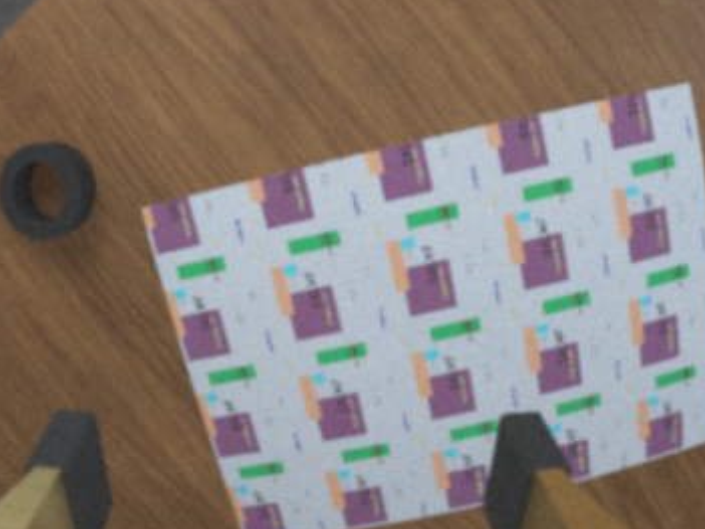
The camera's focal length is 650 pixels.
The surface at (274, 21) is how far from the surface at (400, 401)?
Roughly 0.208 meters.
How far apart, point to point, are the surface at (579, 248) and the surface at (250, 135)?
They're about 0.178 meters apart.
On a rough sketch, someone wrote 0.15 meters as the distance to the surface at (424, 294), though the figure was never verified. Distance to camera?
About 0.33 meters from the camera.
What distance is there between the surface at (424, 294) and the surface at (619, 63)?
About 0.156 meters, straight-line.
